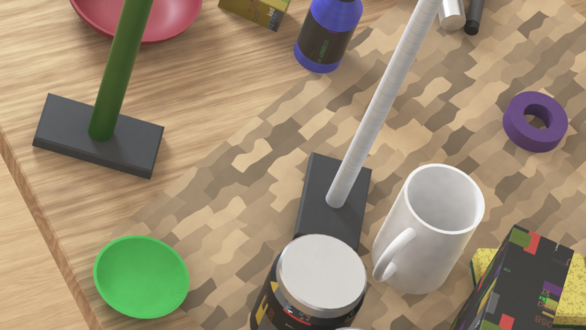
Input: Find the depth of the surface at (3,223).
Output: approx. 8.2 ft
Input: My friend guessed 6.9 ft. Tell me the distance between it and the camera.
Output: approx. 8.2 ft
